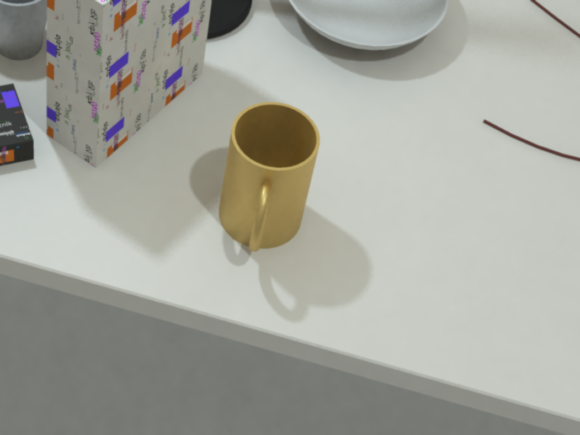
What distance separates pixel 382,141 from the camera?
1.41 metres
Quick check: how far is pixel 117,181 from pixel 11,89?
0.13 metres
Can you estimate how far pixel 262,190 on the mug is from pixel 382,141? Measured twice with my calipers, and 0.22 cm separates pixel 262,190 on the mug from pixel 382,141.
That 0.22 cm doesn't fit this picture. I'd estimate 0.22 metres.
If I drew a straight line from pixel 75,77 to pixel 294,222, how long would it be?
0.23 metres
